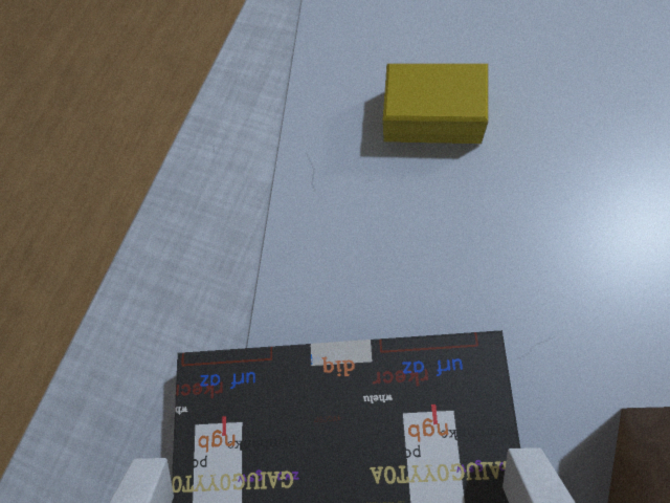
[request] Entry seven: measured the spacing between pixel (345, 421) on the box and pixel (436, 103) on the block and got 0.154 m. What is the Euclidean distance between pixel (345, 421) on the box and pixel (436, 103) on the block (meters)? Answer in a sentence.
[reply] Taking depth into account, pixel (345, 421) on the box and pixel (436, 103) on the block are 0.154 m apart.
